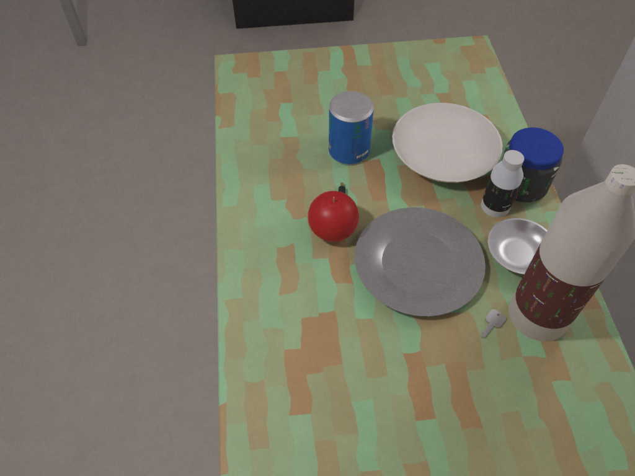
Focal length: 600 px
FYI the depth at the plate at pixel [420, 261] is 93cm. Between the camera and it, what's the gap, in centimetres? 93
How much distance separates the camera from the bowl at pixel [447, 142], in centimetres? 107.7
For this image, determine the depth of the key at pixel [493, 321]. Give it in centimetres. 87.1
